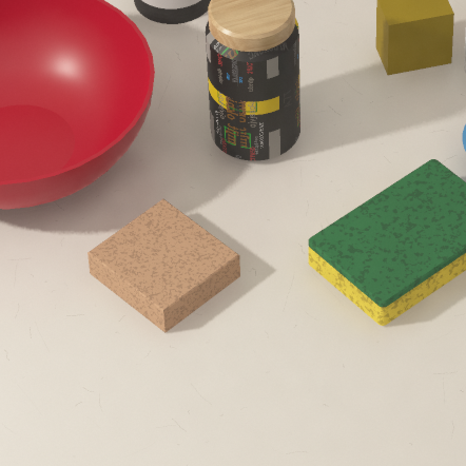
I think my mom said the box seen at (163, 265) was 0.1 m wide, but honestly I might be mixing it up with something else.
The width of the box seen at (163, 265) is 0.08 m.
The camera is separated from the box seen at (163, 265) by 1.47 m.
